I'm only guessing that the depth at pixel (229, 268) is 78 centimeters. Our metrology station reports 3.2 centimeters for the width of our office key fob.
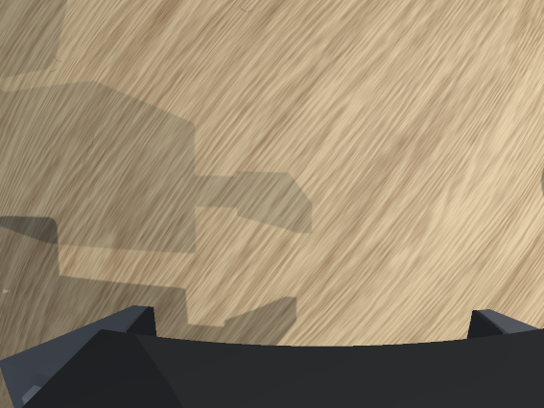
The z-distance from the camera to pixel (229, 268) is 20 centimeters.
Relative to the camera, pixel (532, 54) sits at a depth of 17.8 centimeters.
